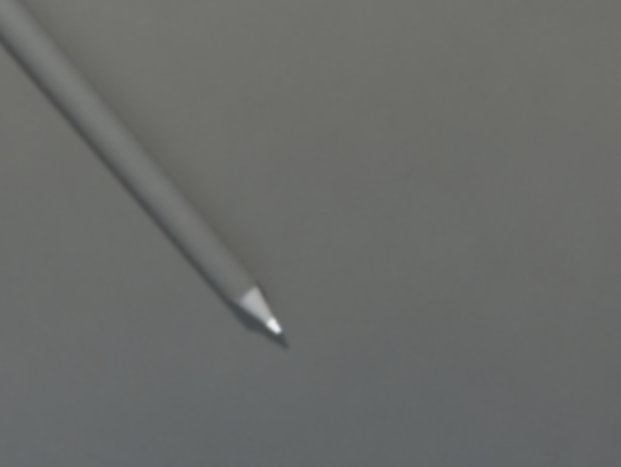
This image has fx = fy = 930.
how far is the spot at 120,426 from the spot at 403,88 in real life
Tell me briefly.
Approximately 9.8 centimetres.

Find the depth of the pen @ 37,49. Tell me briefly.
The pen @ 37,49 sits about 17.4 centimetres away.

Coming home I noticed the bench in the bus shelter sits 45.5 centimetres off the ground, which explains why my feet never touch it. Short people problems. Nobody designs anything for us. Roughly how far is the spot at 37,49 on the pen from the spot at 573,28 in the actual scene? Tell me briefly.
Roughly 10.4 centimetres.

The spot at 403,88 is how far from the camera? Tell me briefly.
It's roughly 18.6 centimetres from the lens.

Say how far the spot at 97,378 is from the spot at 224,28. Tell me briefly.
~8.2 centimetres

